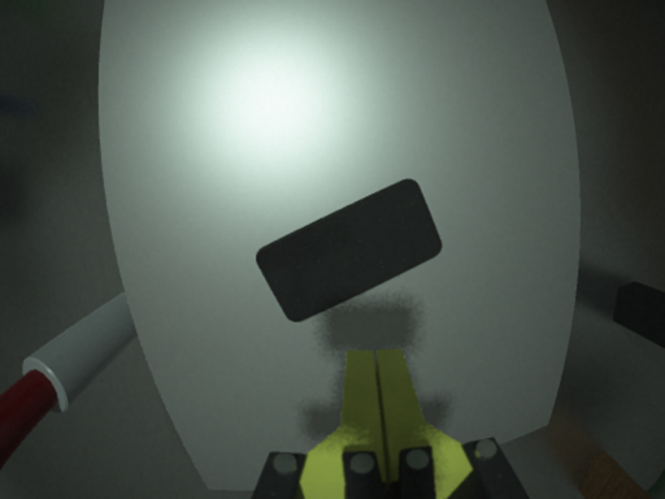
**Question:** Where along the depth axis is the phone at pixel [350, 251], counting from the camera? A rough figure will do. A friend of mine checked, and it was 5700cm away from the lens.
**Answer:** Roughly 28cm. The 5700cm figure must have the wrong number or unit.

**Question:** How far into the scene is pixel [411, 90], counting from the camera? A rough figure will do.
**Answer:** 26cm.

